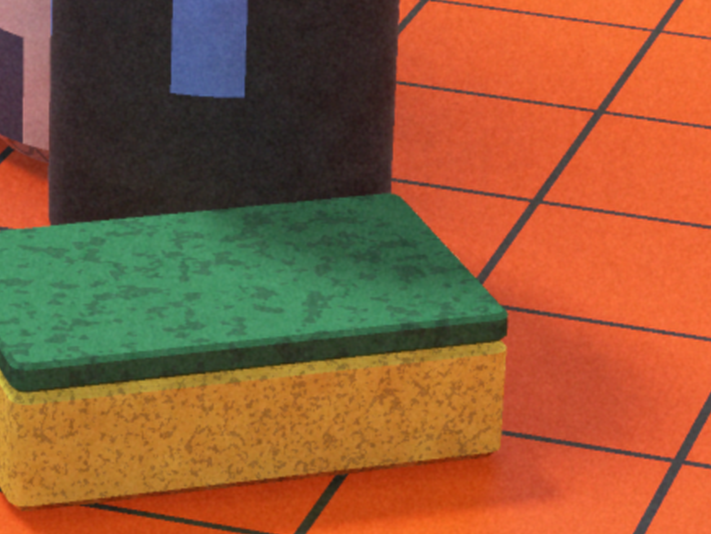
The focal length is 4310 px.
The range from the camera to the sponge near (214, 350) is 31.7 in.
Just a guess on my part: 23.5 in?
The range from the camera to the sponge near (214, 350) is 31.7 in.
